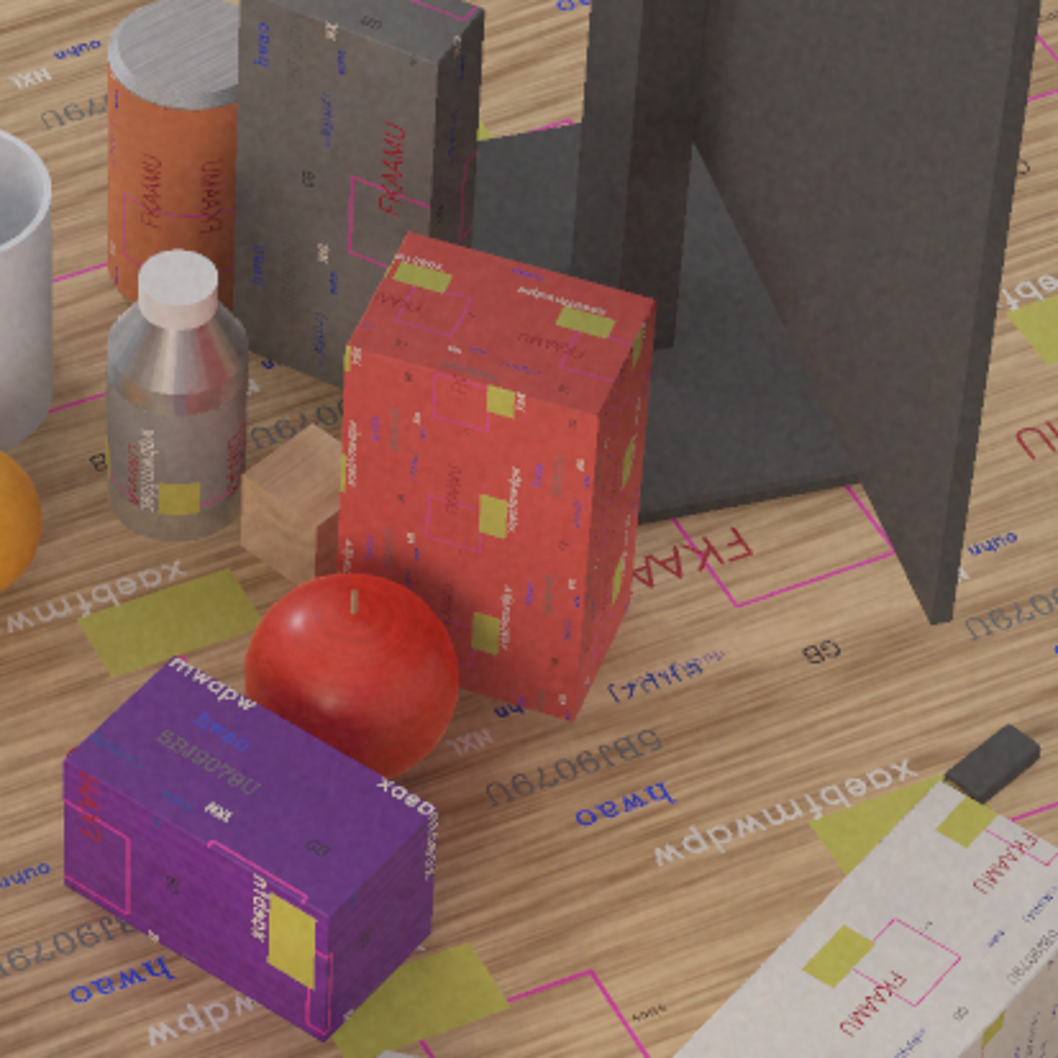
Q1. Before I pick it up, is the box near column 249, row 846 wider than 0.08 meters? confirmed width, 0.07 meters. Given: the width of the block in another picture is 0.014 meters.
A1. no

